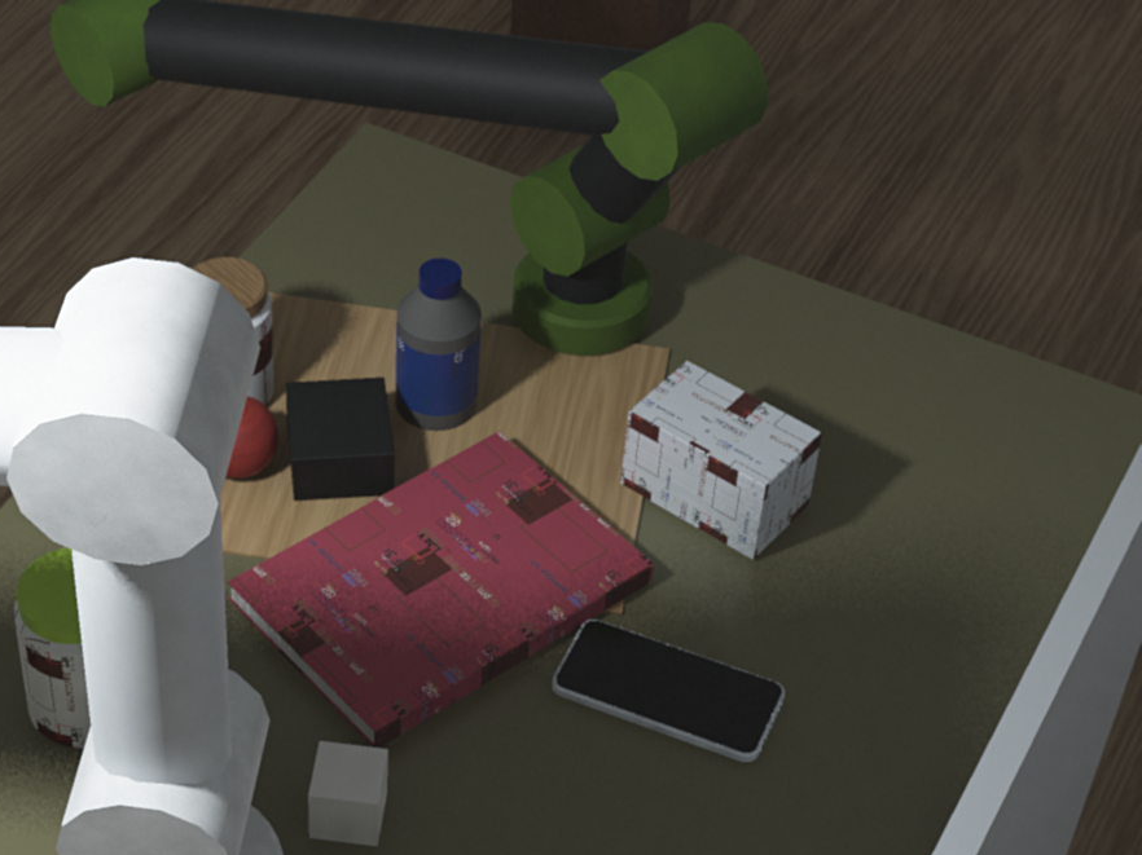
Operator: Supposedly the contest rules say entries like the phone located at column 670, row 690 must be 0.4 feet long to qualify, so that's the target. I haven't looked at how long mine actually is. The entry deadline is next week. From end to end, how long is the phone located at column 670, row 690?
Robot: Around 0.5 feet.
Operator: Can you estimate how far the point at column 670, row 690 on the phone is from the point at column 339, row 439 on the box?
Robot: Around 1 foot.
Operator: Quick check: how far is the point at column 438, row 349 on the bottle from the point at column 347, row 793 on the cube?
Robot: Around 1.2 feet.
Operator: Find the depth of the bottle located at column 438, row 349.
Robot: Around 5.6 feet.
